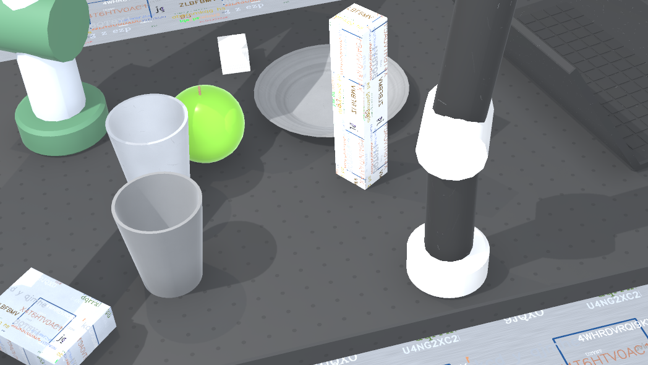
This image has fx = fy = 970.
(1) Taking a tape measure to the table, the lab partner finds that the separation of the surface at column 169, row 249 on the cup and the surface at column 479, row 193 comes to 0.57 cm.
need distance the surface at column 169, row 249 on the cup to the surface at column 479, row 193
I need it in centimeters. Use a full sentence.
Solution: It looks closer to 32.7 cm, so I'd double-check that 0.57 cm.
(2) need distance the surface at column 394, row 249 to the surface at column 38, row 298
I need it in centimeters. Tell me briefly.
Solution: Just about 33.1 cm.
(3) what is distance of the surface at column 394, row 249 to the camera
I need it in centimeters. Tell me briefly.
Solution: That's 93.2 cm.
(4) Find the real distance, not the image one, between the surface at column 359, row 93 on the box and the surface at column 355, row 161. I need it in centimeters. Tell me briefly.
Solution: Around 8.8 cm, point to point.
